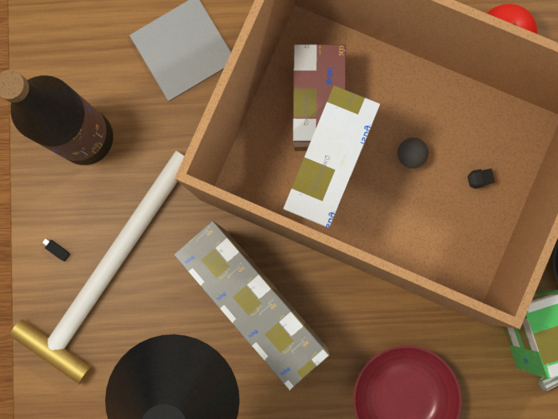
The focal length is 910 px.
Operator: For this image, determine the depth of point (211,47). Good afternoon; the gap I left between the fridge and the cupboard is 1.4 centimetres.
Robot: About 121.8 centimetres
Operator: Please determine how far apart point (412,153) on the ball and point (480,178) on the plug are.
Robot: About 9.6 centimetres
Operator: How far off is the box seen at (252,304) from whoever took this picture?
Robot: About 103 centimetres
